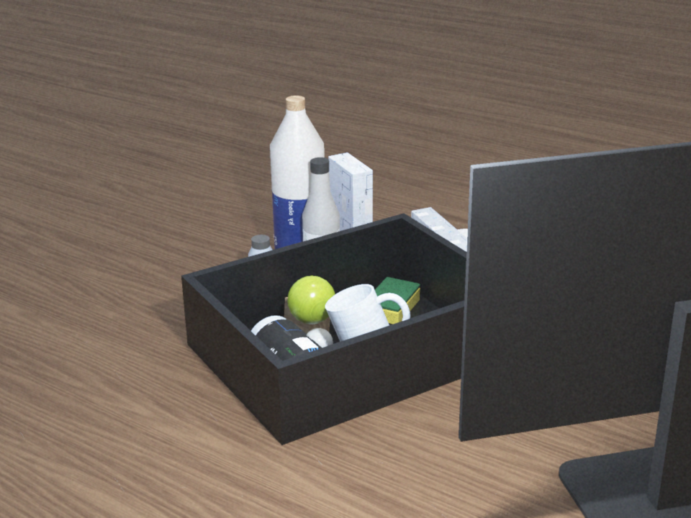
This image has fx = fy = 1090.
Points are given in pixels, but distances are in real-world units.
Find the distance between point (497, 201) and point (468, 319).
13.5cm
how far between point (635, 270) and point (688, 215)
7.9cm
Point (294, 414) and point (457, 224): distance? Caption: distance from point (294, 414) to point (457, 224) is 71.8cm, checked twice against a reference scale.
71.8cm
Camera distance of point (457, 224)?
202.8cm
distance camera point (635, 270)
116.6cm
